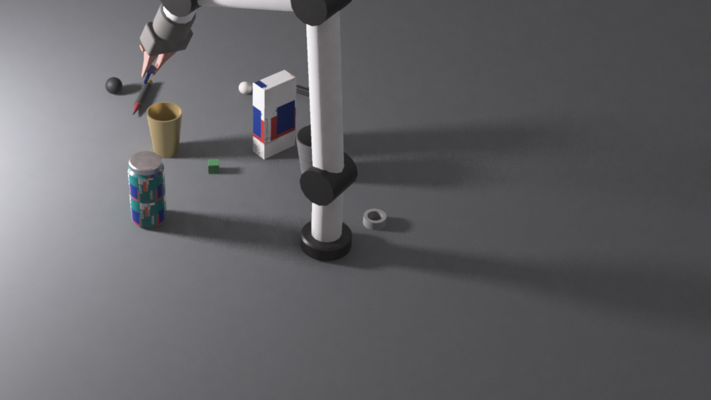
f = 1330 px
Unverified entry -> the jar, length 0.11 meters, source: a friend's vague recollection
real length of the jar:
0.16 meters
